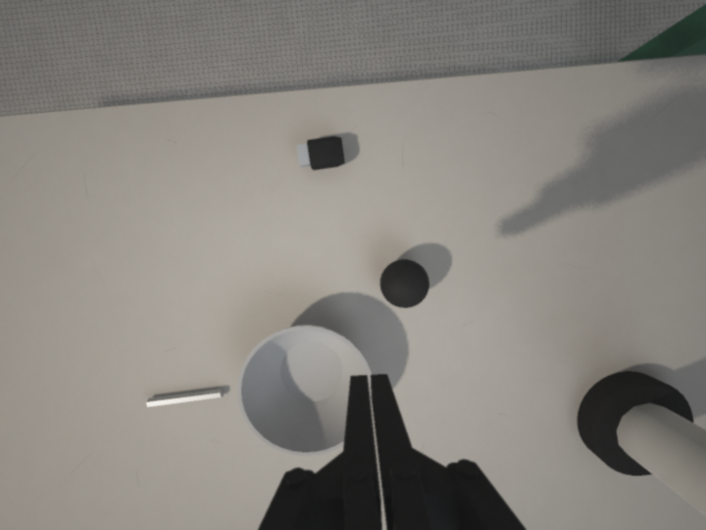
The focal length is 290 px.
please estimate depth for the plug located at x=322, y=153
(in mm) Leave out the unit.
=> 226
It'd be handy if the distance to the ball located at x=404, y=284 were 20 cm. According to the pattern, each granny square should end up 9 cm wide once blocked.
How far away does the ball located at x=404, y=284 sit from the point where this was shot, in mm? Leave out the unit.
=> 214
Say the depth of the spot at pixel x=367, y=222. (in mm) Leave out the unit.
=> 248
